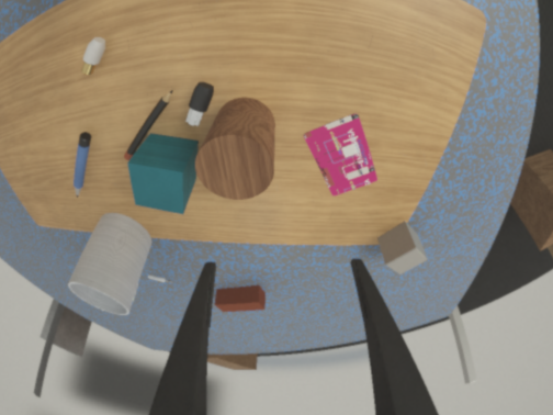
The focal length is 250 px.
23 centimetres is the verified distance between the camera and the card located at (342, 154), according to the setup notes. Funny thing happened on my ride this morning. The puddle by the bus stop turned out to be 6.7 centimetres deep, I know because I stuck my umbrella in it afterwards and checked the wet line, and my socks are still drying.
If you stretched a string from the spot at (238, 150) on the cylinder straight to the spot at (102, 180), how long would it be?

Straight line: 21.7 centimetres.

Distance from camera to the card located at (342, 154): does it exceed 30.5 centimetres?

no

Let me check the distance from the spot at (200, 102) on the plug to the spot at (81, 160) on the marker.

It comes to 16.5 centimetres.

